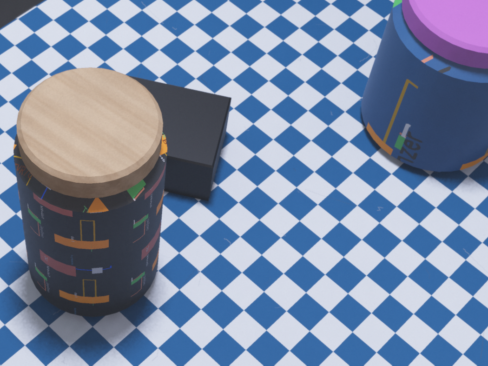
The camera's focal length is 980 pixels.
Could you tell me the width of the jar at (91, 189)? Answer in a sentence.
The jar at (91, 189) has a width of 6.6 centimetres.
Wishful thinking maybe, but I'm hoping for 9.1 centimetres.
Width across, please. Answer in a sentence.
The physical width of the jar at (91, 189) comes out to 6.6 centimetres.
